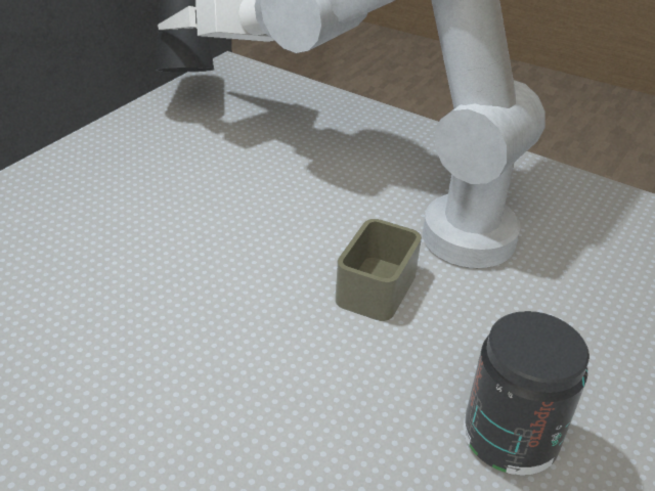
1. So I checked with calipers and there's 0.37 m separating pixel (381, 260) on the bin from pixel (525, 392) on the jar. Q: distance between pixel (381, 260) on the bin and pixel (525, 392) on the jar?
0.37 m
